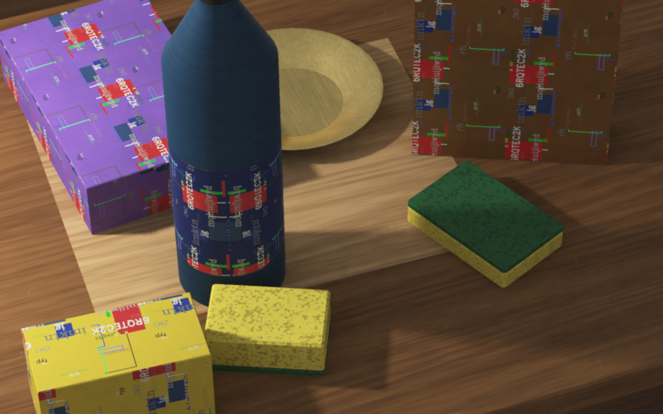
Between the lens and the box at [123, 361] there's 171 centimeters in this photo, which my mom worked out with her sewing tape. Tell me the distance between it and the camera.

That's given as 171 centimeters.

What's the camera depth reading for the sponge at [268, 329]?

That's 178 centimeters.

